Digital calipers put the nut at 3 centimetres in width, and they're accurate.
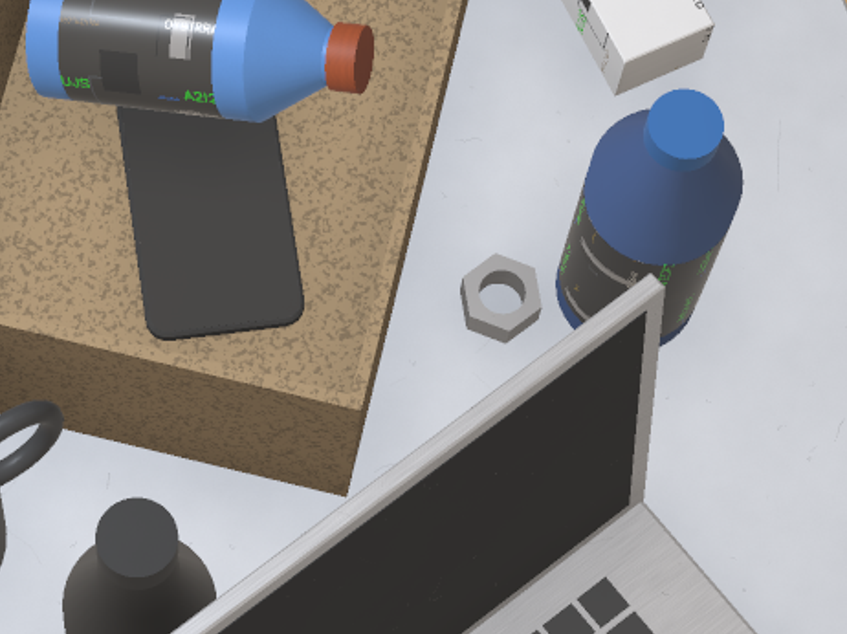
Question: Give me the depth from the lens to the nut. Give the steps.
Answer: Real span ≈ 3.0 cm (from the question)
Edges: (462, 284), (539, 313)
Apparent span = √((539 − 462)² + (313 − 284)²) = 82 px
Focal length ≈ 3280 px
Depth = focal length × real span / apparent span = 3280 × 3.0 / 82 = 120.0 cm
